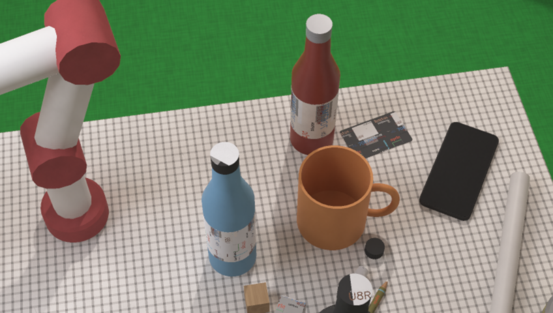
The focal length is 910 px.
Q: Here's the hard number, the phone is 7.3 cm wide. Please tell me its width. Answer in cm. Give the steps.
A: Actual span ≈ 7.3 cm (from the question)
Answer: 7.3 cm
